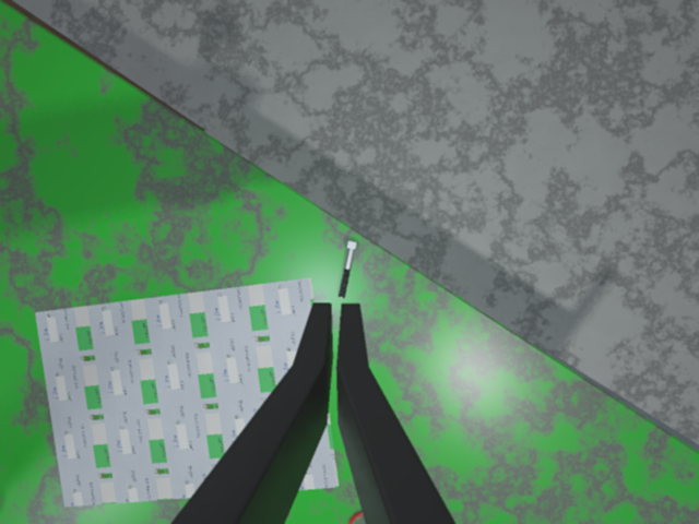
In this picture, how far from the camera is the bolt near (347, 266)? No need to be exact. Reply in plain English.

The distance from the camera to the bolt near (347, 266) is 35 cm.

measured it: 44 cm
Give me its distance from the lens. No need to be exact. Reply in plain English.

The bolt near (347, 266) has a depth from the camera of 44 cm.

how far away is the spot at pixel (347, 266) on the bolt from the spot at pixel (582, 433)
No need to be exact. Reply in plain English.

The distance from the spot at pixel (347, 266) on the bolt to the spot at pixel (582, 433) is 33 cm.

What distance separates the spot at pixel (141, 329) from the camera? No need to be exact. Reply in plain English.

Along the camera's viewing axis, the spot at pixel (141, 329) is 48 cm out.

